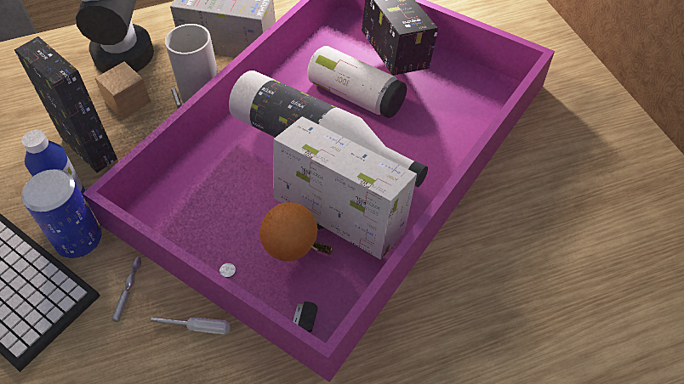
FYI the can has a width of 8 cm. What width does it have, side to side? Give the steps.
Actual span ~ 8.0 cm (as stated)
No estimate is needed, so the answer is 8.0 cm.
